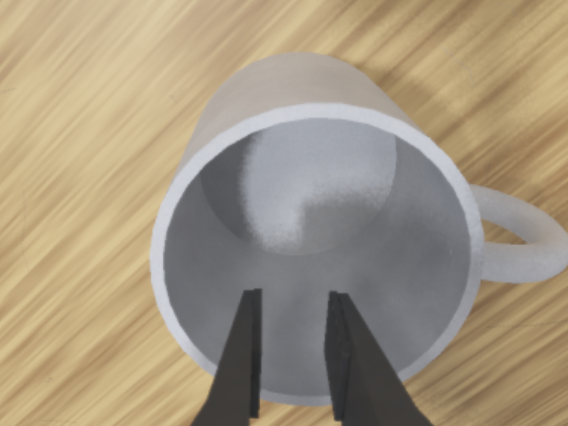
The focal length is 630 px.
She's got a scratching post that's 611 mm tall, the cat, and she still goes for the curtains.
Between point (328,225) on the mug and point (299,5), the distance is 77 mm.
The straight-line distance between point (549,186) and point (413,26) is 78 mm.
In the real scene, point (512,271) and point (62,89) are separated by 157 mm, point to point.
